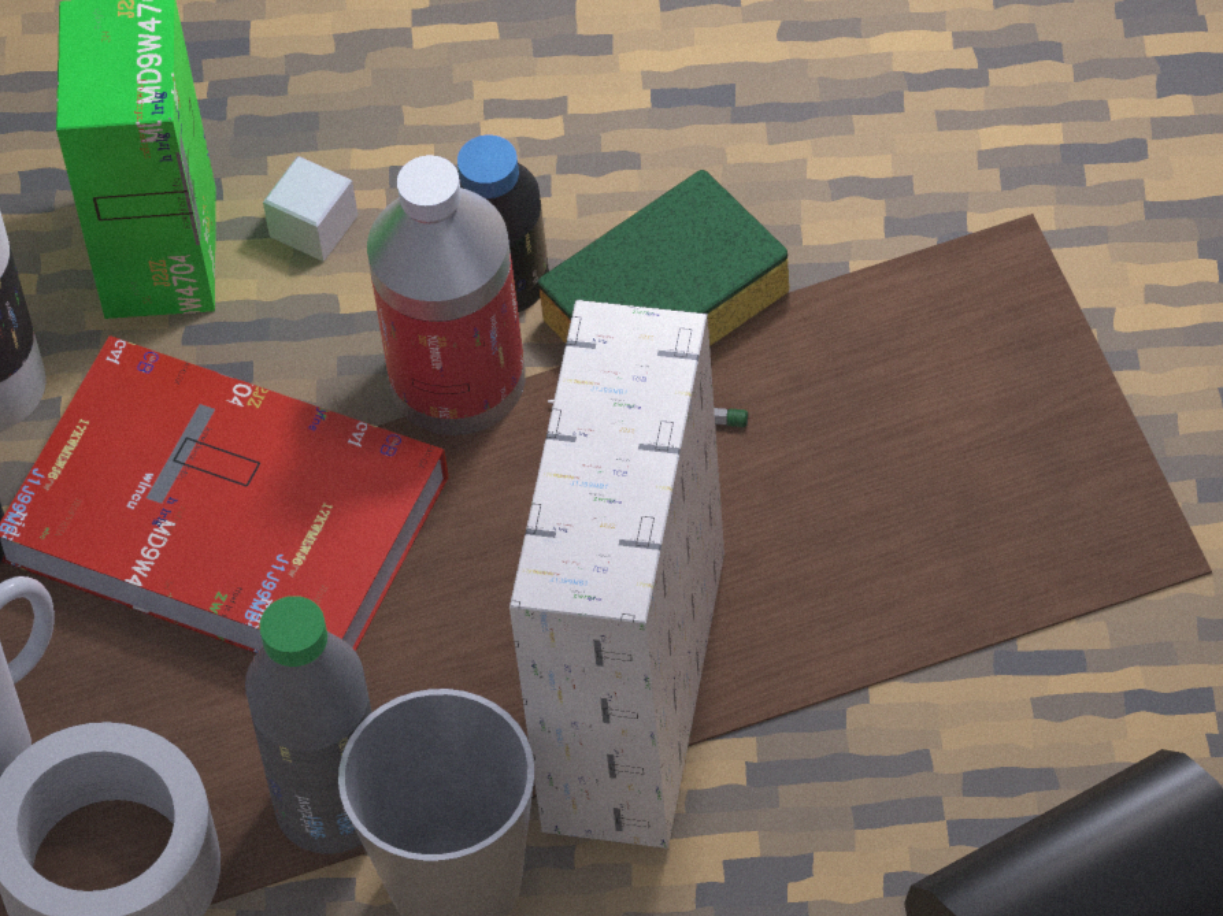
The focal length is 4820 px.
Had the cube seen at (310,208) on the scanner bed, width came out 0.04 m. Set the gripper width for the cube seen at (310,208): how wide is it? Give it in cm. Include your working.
Real span ~ 4.0 cm (your figure)
There's nothing to calculate: the width is 4.0 cm.
